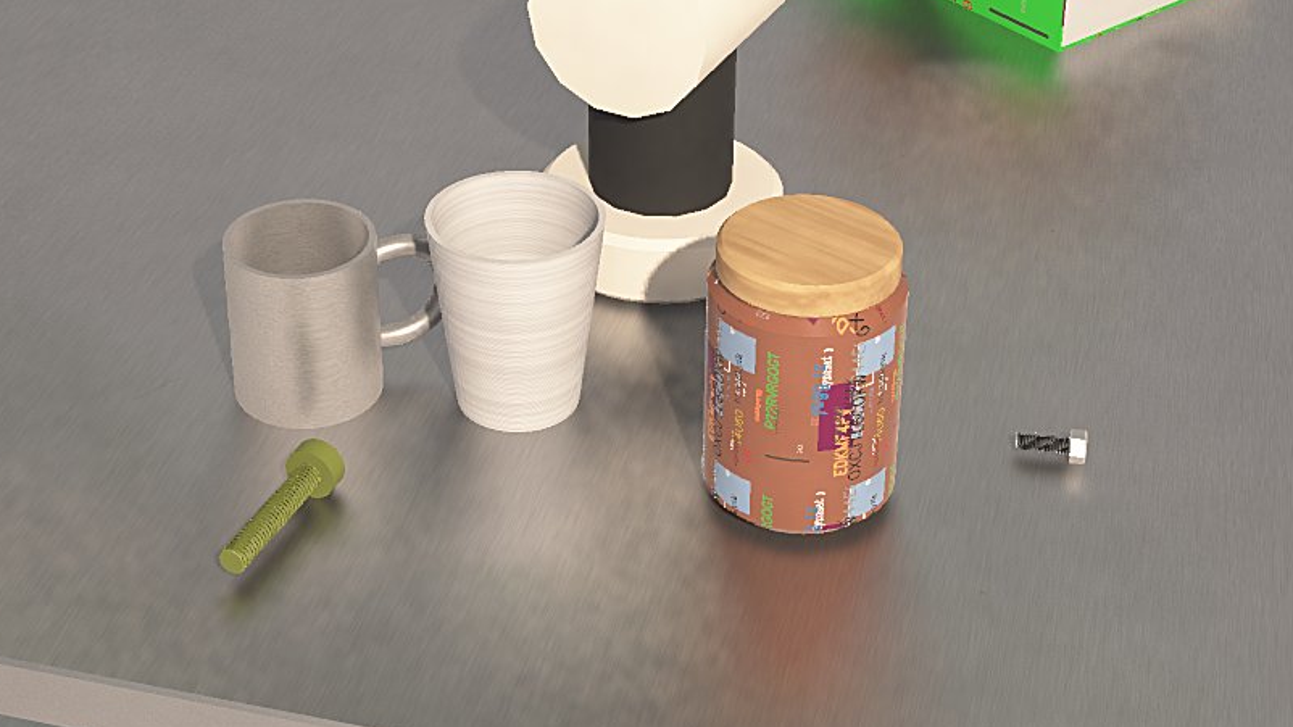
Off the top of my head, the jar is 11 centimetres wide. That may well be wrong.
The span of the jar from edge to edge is 7.7 centimetres.
